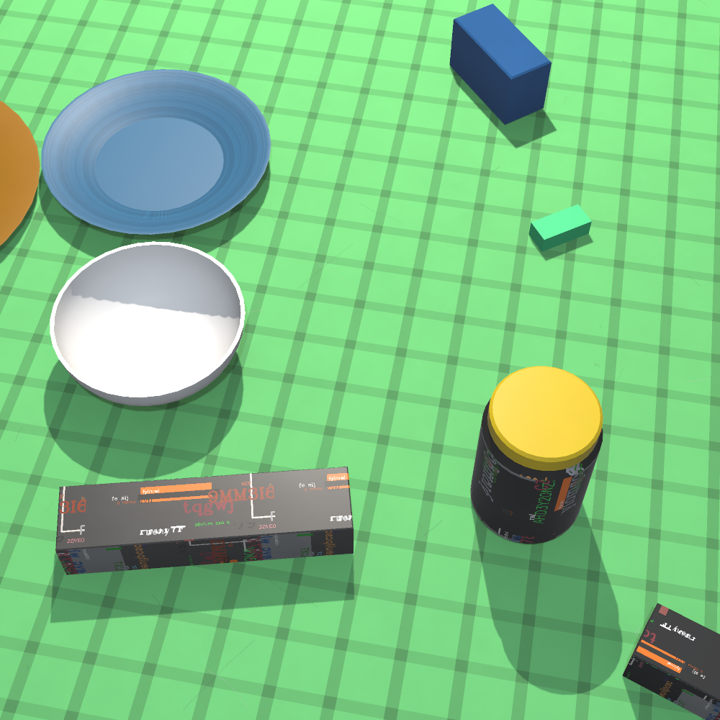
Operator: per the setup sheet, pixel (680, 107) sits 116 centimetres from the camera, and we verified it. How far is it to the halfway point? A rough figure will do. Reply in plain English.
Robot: That comes to 58 centimetres.
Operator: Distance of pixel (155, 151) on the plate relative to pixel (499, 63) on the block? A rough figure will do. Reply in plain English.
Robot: 33 centimetres
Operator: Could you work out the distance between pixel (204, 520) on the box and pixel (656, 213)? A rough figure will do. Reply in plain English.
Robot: It comes to 50 centimetres.
